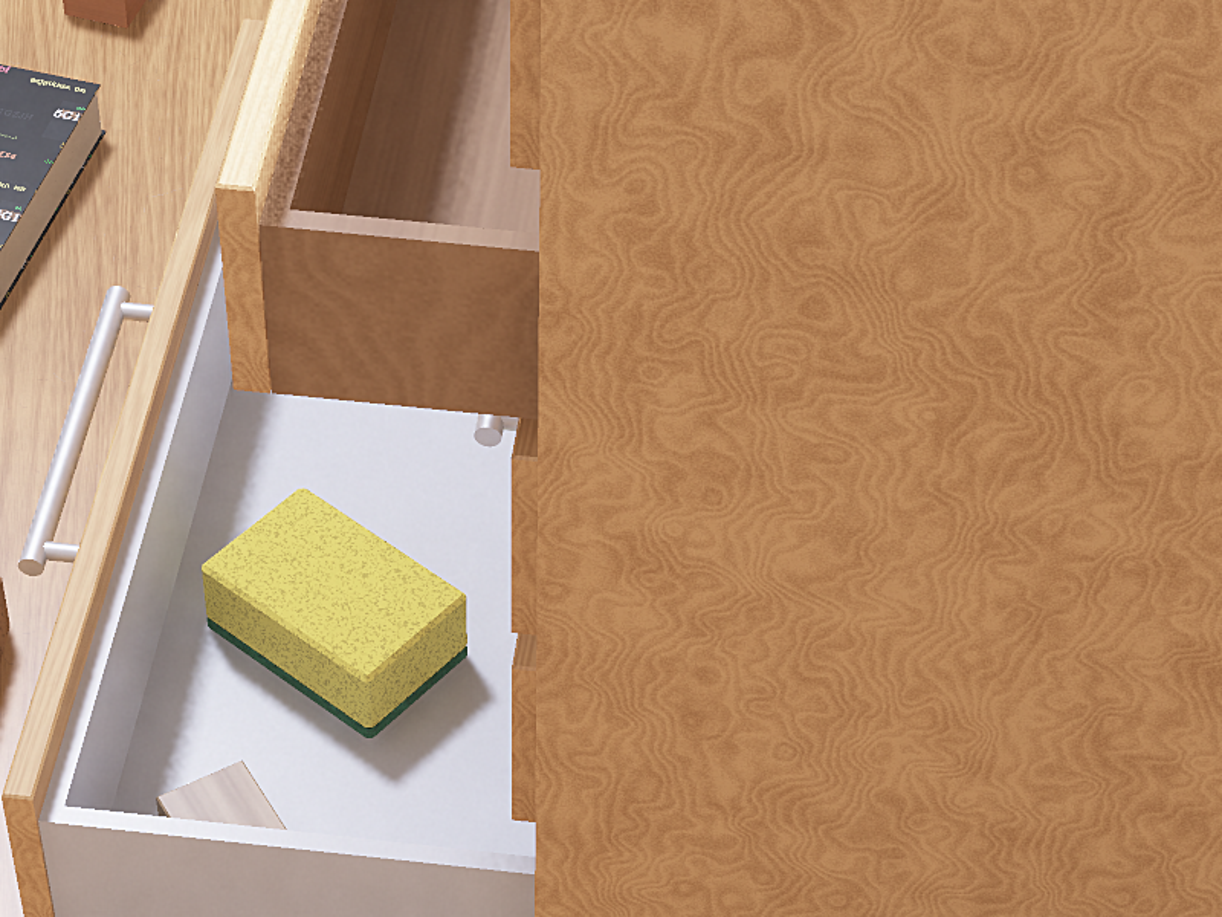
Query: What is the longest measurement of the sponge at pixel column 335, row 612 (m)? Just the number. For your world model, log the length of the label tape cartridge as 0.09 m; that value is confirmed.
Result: 0.1
